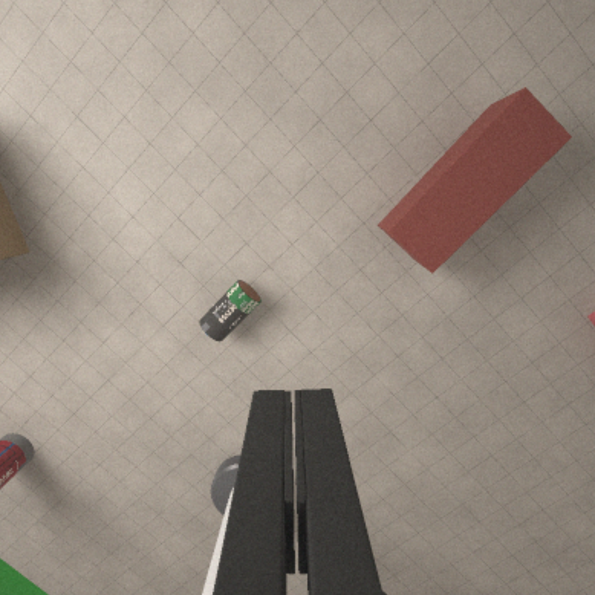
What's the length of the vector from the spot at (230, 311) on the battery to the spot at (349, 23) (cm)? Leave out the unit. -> 28.5
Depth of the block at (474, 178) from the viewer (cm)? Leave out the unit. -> 31.9
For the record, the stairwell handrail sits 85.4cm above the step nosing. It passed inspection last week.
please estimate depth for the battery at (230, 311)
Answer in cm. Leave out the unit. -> 39.5
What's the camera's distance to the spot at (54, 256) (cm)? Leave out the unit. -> 42.4
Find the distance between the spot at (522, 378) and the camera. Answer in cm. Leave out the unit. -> 43.1
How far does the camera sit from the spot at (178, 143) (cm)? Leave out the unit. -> 38.6
